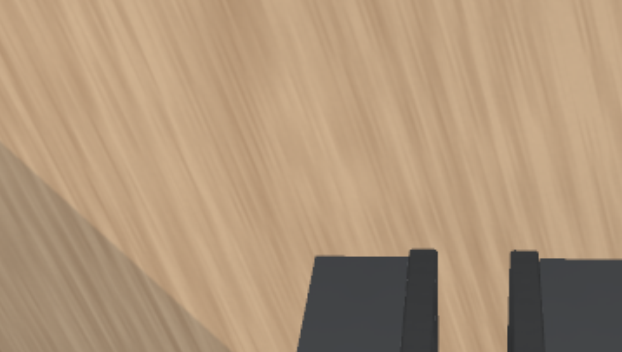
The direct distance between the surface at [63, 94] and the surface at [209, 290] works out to 1.4 inches.
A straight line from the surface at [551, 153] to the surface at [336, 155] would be 1.1 inches long.
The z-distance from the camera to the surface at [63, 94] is 5.9 inches.
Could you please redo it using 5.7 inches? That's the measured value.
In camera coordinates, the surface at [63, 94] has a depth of 5.7 inches.
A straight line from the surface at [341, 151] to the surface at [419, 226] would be 0.6 inches long.
